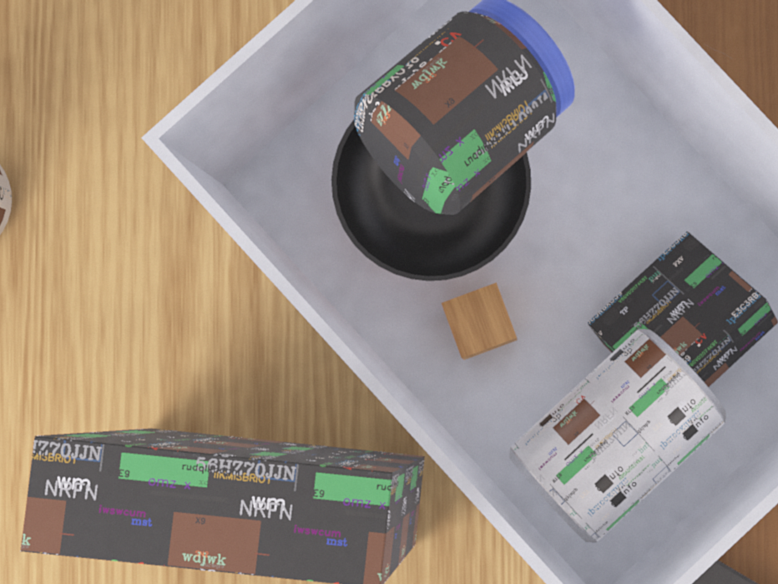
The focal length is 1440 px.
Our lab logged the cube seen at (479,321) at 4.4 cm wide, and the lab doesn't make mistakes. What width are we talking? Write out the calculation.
Actual span = 4.4 cm (your figure)
Answer: 4.4 cm
